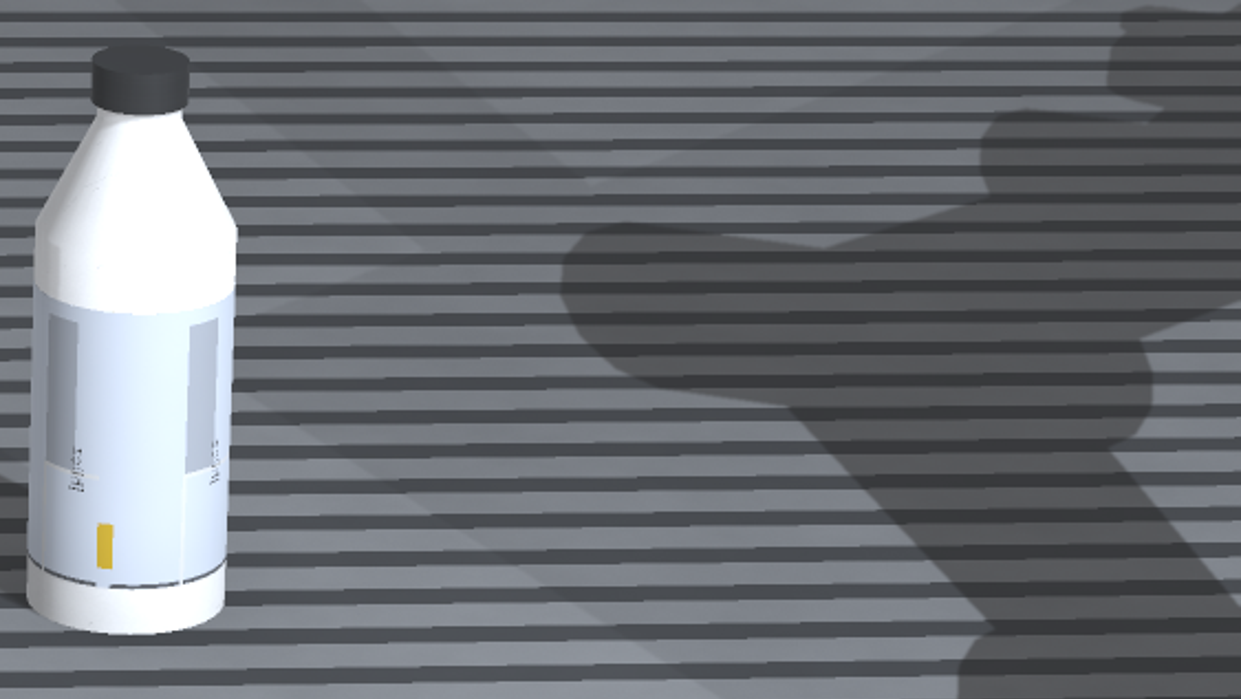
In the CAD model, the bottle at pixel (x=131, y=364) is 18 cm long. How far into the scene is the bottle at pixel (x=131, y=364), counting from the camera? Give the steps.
Real size = 18.0 cm (as stated)
Opposite edges: (125, 634), (140, 45)
Apparent size = sqrt((140 - 125)**2 + (634 - 45)**2) = 589 px
Focal length ~ 7270 px
Distance = focal length * real size / apparent size = 7270 * 18.0 / 589 = 222.2 cm
